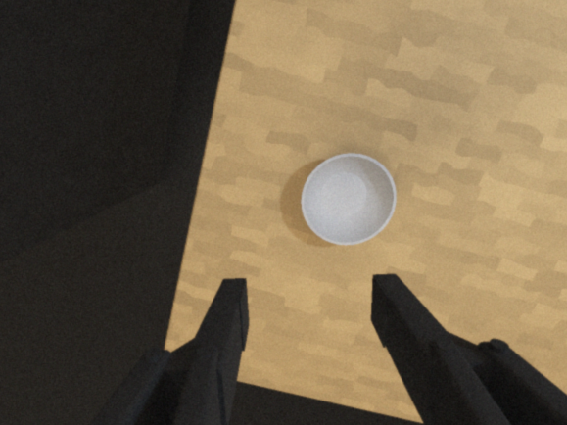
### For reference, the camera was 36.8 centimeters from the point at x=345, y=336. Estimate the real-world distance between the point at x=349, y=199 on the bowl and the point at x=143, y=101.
72.1 centimeters.

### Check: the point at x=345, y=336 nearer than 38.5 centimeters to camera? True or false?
True.

